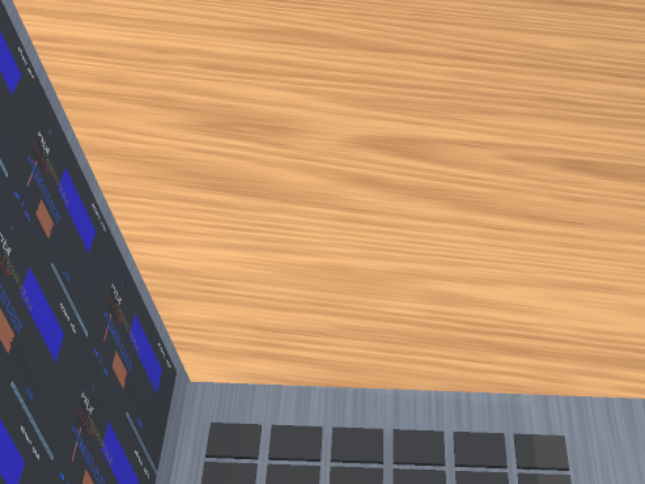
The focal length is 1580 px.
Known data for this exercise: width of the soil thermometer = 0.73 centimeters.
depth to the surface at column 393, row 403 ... 51 centimeters.
